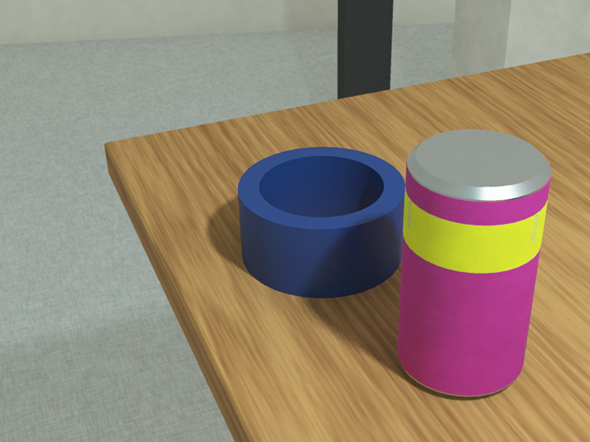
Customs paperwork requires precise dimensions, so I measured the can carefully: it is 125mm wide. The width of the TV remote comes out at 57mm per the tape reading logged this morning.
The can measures 125mm across.
